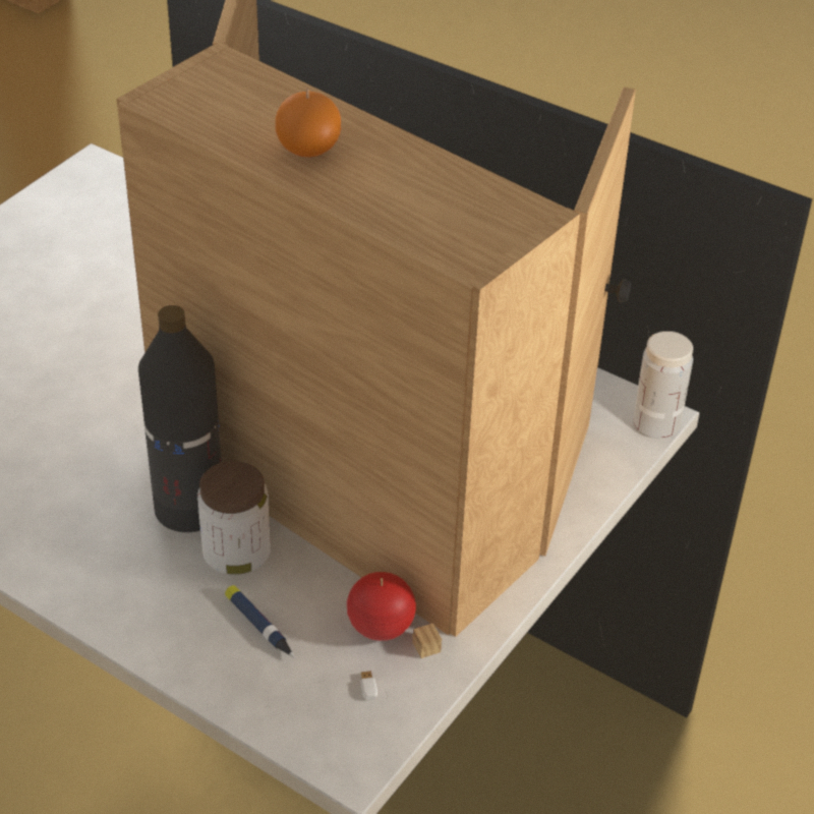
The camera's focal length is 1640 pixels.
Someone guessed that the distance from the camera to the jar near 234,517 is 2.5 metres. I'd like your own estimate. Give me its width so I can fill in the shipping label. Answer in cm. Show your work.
Distance ≈ 190.1 cm
Endpoints: (199, 520), (267, 514)
Size in the image = √((267 − 199)² + (520 − 514)²) = 68 px
Physical size = distance × size in the image ÷ focal length = 190.1 × 68 ÷ 1640 = 7.9 cm
